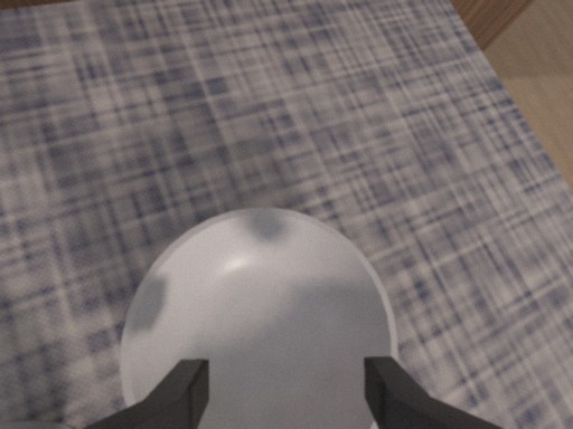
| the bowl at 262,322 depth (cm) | 15.9 |
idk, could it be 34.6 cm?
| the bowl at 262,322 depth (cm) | 15.9 |
